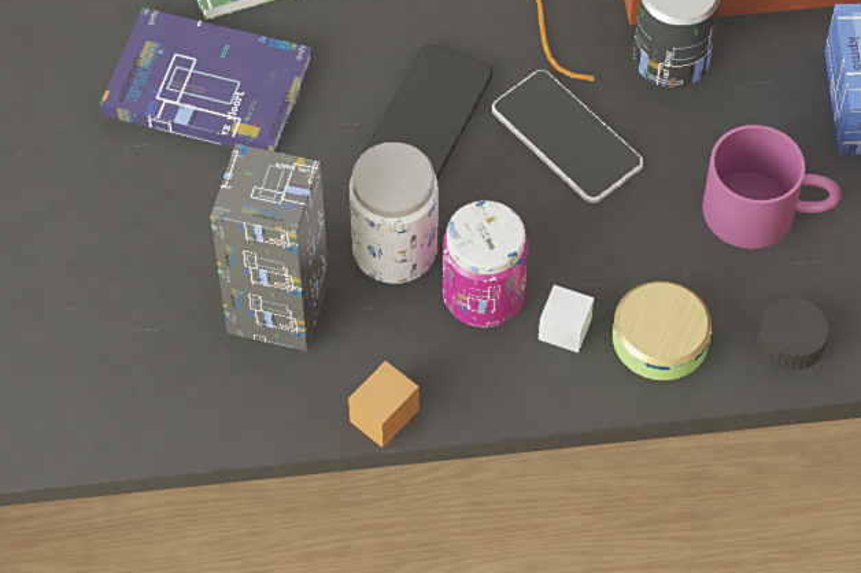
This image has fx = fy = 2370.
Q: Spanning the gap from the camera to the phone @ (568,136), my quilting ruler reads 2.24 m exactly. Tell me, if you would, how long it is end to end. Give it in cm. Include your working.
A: Distance ≈ 224.0 cm (as stated)
Opposite edges: (514, 86), (619, 184)
Size in pixels = √((619 - 514)² + (184 - 86)²) = 144 px
Physical size = distance · size in pixels / focal length = 224.0 · 144 / 2370 = 13.6 cm
